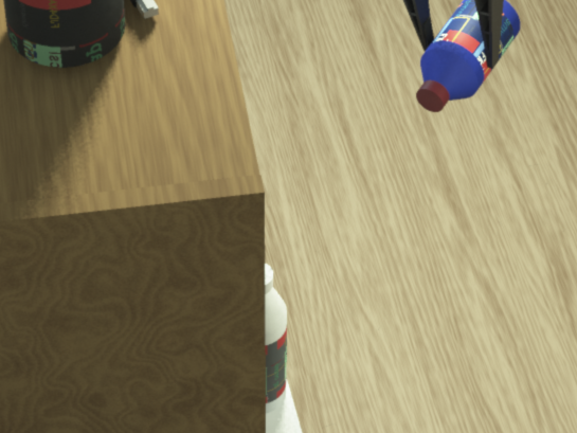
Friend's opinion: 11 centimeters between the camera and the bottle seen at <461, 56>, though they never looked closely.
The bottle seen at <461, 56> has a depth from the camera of 208 centimeters.
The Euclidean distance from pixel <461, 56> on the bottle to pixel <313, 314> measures 92 centimeters.
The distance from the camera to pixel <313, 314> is 294 centimeters.
